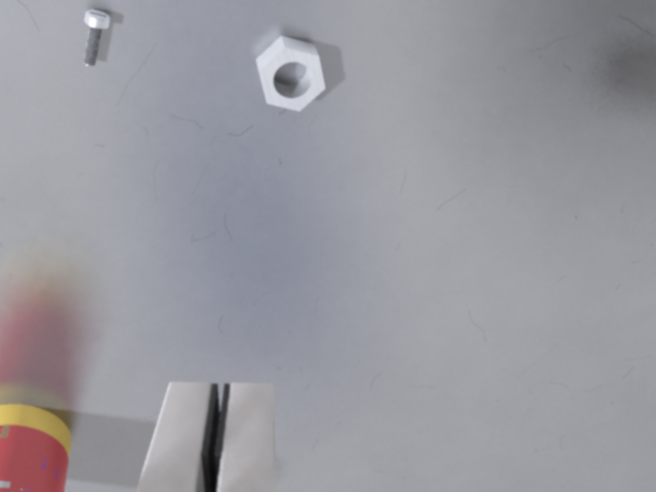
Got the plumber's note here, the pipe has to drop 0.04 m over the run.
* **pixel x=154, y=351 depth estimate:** 0.4 m
